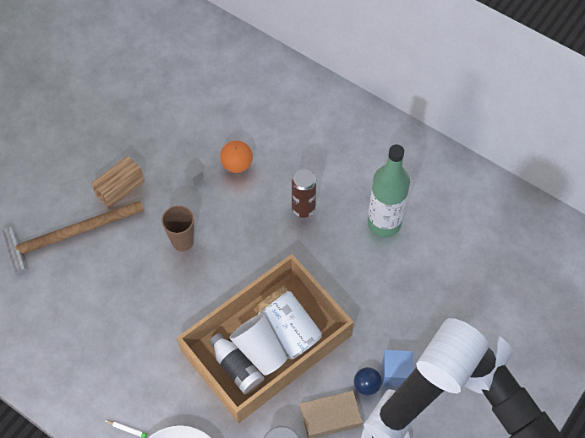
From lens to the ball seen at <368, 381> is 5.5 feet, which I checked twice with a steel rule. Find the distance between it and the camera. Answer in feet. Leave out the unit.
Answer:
5.5
